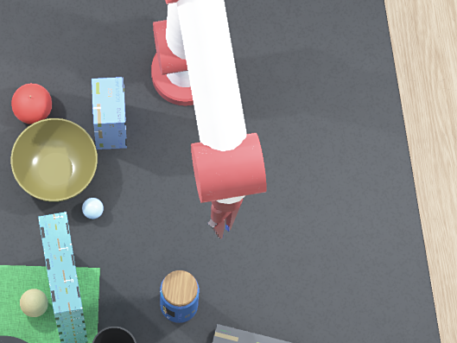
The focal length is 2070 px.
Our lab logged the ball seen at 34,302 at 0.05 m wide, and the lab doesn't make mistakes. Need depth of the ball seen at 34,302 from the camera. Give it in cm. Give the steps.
Real size ~ 5.0 cm (as stated)
Endpoints: (24, 312), (43, 293)
Size in pixels = sqrt((43 - 24)**2 + (312 - 293)**2) = 27 px
Depth = focal length * real size / size in pixels = 2070 * 5.0 / 27 = 383.3 cm
